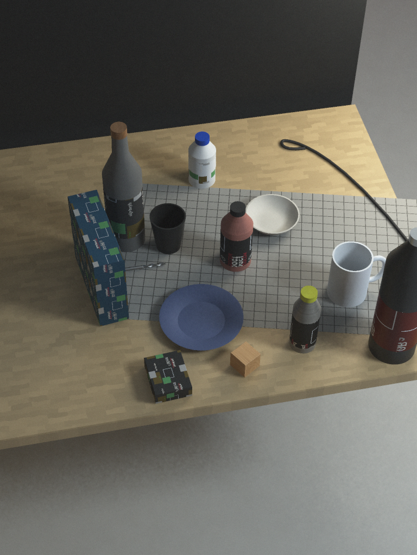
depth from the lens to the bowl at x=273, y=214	7.1 ft
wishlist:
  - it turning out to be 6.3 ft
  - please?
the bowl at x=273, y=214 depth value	7.1 ft
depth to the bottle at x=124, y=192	6.5 ft
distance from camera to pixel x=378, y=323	6.2 ft
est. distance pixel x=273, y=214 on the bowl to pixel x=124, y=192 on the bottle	1.2 ft
